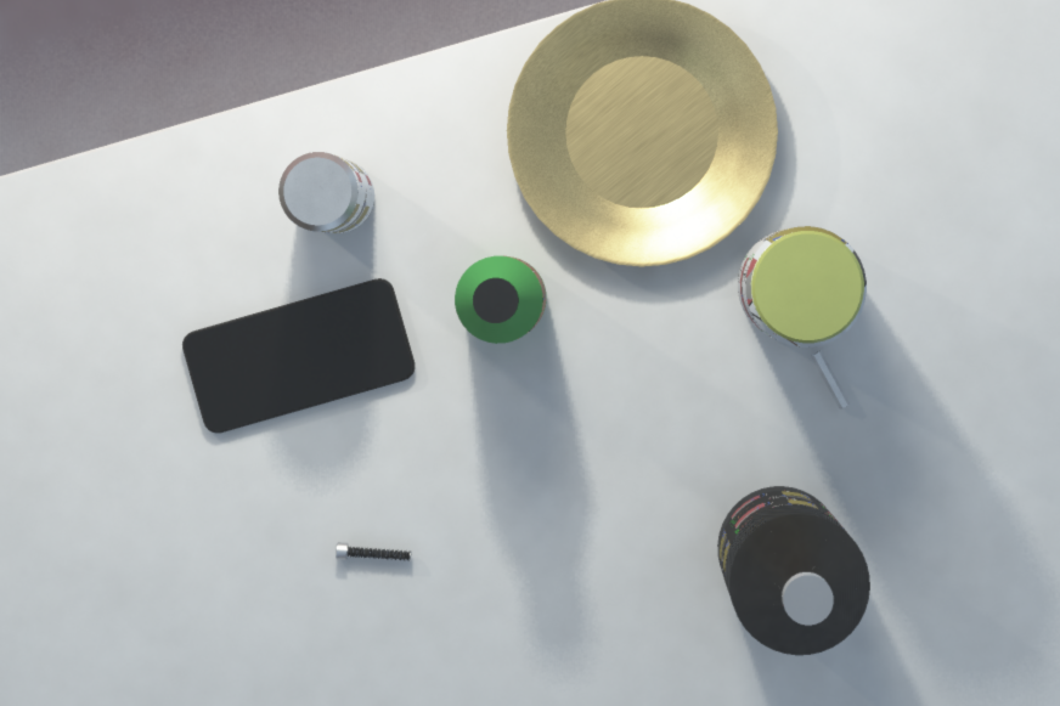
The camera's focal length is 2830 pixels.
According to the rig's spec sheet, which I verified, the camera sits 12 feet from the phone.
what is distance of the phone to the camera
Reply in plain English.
You said it's 12 feet.
